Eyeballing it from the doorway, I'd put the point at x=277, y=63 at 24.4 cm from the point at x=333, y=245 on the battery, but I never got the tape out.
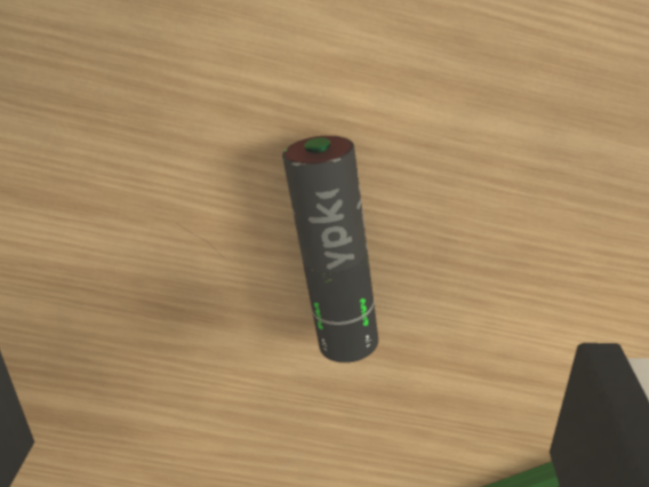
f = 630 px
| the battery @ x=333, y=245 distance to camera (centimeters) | 12.5 |
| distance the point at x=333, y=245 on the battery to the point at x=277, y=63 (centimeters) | 3.7 |
